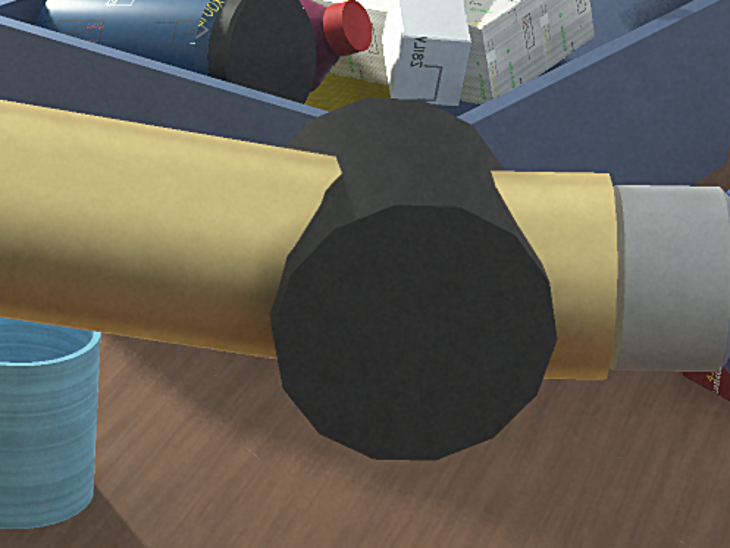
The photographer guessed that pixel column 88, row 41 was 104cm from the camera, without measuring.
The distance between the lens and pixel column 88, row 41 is 132.9cm.
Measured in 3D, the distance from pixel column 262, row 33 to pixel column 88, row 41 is 9.3cm.
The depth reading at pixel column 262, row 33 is 133.1cm.
